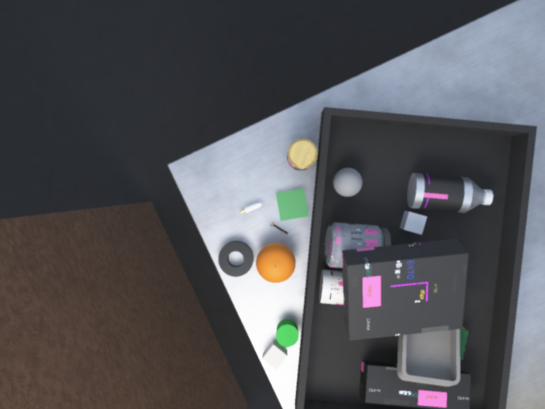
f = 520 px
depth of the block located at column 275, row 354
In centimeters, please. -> Roughly 102.9 cm.
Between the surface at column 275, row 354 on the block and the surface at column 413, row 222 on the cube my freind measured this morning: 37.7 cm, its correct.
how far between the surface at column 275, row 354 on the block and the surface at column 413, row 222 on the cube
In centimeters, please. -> 37.7 cm.
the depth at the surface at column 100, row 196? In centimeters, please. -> Roughly 188.2 cm.
